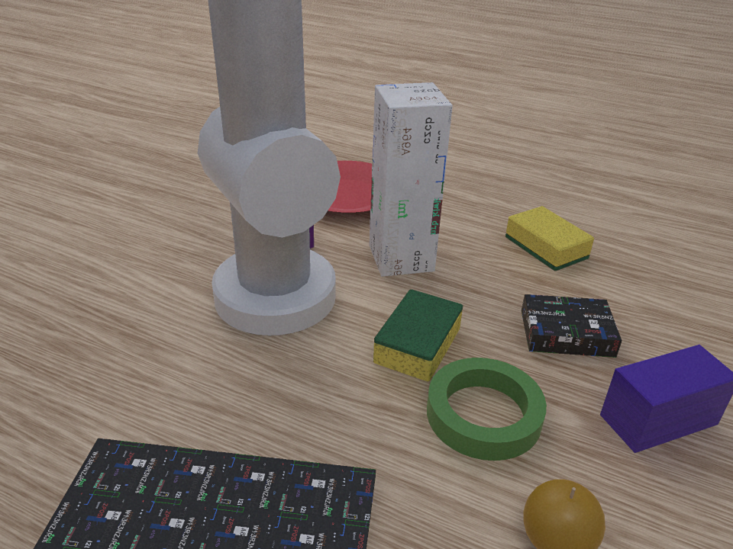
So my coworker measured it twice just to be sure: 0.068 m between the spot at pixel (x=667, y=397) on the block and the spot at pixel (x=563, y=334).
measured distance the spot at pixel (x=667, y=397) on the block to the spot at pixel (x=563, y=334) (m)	0.068
